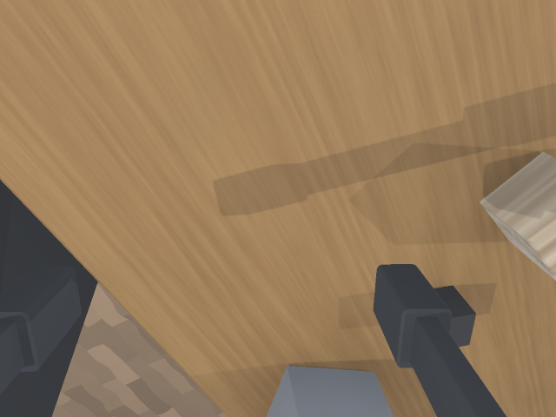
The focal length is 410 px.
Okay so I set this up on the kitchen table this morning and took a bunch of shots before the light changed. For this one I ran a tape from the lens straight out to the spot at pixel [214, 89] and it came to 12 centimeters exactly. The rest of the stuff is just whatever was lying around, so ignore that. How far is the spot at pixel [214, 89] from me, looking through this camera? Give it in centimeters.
12 centimeters
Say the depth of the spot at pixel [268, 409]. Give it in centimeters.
19.4 centimeters
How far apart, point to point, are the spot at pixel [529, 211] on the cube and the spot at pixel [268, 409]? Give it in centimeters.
14 centimeters
